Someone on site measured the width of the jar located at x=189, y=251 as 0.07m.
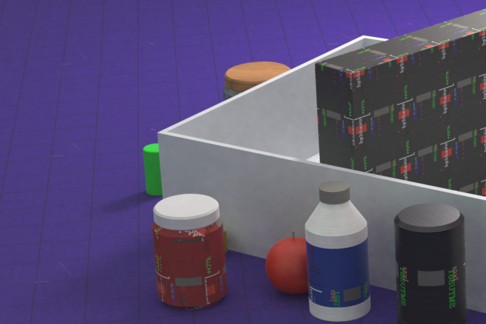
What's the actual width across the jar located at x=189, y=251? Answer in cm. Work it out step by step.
Actual span ≈ 7.0 cm (as stated)
There's nothing to calculate: the width is 7.0 cm.
